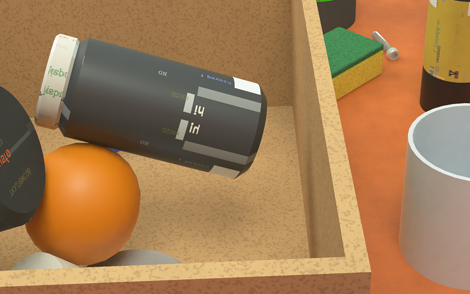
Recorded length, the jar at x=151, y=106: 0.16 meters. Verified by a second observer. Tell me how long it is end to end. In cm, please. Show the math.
True size ≈ 16.0 cm (your figure)
Answer: 16.0 cm
